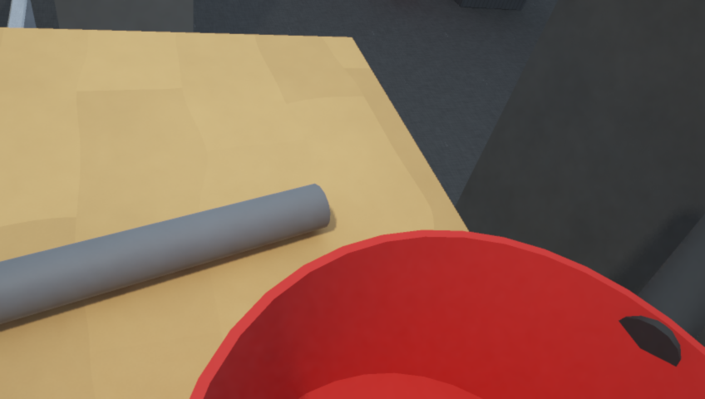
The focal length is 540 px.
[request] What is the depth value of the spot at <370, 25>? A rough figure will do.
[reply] 2.23 m, roughly.
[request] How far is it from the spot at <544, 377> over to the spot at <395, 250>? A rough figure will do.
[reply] Approximately 0.09 m.
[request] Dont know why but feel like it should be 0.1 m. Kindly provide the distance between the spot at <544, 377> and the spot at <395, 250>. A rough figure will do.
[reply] 0.09 m
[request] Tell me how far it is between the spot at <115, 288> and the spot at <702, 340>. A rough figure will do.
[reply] Around 0.42 m.
